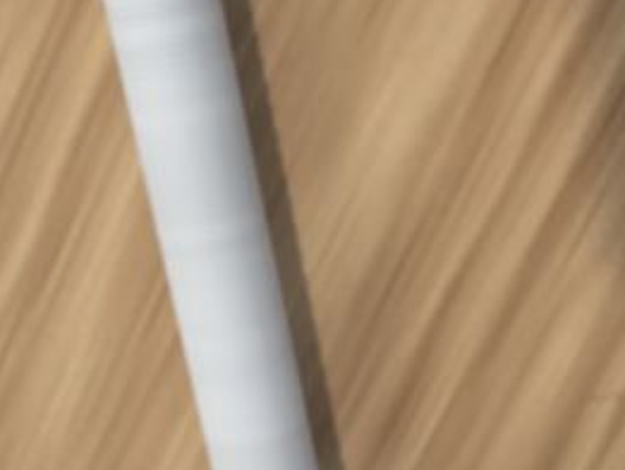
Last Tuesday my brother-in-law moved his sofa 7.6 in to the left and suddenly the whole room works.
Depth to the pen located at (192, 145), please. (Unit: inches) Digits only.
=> 4.3
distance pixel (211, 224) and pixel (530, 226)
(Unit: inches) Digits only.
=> 1.1
